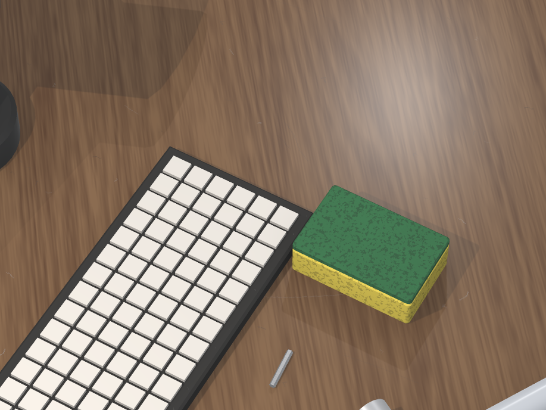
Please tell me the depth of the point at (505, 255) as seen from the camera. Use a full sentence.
Along the camera's viewing axis, the point at (505, 255) is 1.56 metres out.
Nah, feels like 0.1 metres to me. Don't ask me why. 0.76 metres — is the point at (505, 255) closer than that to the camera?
No.
